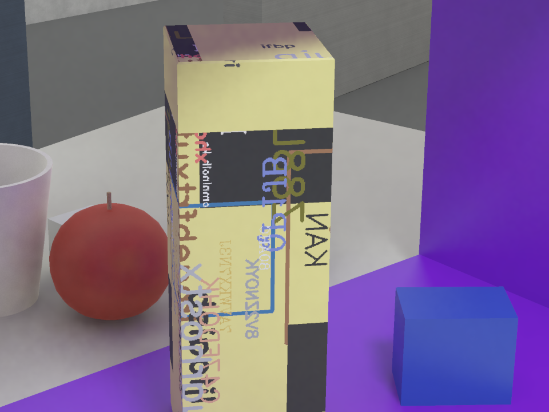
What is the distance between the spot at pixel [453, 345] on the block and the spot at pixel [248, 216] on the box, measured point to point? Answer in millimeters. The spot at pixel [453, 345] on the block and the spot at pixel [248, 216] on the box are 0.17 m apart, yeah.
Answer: It comes to 170 mm.
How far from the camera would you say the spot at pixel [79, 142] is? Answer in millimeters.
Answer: The depth is 1270 mm.
